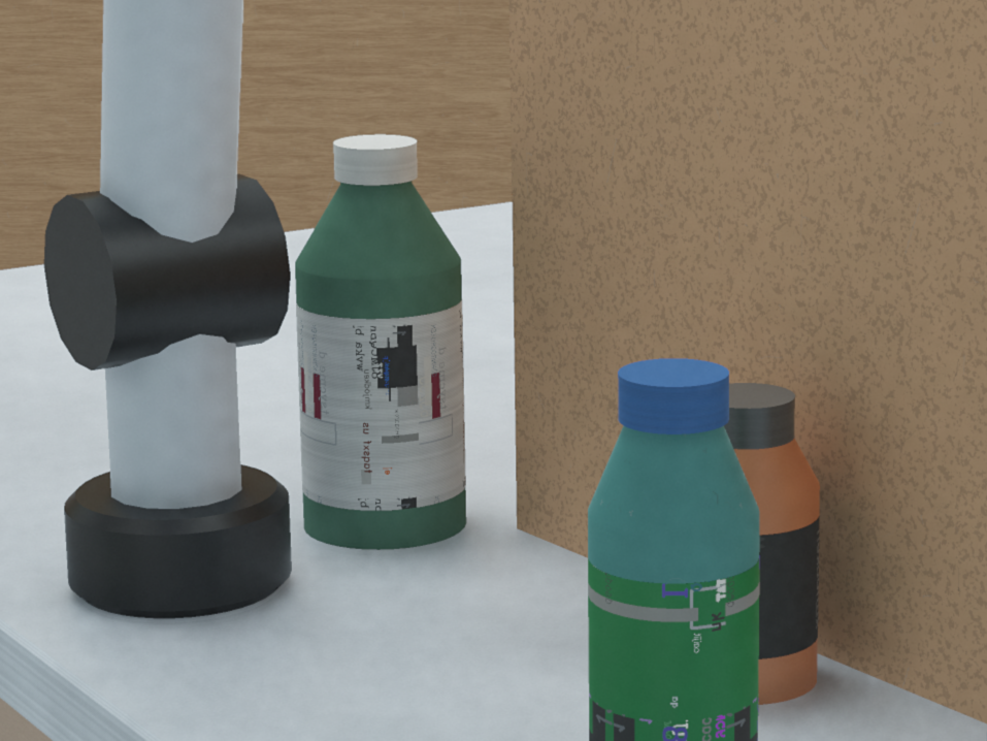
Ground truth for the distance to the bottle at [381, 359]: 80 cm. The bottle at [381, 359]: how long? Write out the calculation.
Depth = 80.0 cm (your figure)
Opposite edges: (374, 135), (385, 550)
Size in the image = √((385 − 374)² + (550 − 135)²) = 415 px
Focal length ≈ 2700 px
Physical size = depth × size in the image / focal length = 80.0 × 415 / 2700 = 12.3 cm
